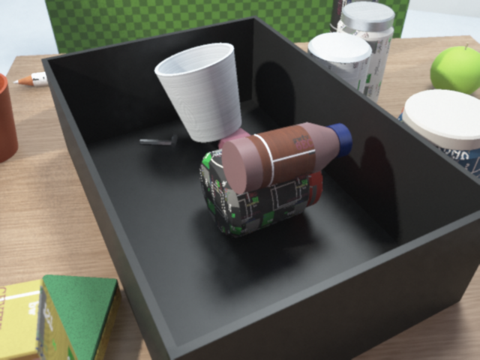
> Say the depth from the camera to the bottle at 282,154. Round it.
Around 38 cm
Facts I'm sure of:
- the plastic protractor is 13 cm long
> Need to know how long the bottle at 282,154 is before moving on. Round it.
Around 12 cm
